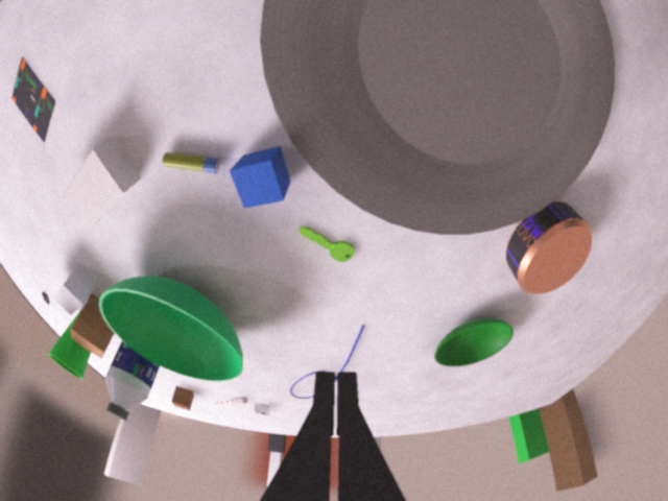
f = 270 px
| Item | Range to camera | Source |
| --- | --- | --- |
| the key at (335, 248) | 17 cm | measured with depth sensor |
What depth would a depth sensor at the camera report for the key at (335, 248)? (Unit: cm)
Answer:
17 cm
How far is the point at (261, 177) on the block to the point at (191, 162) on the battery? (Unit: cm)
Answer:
4.6 cm
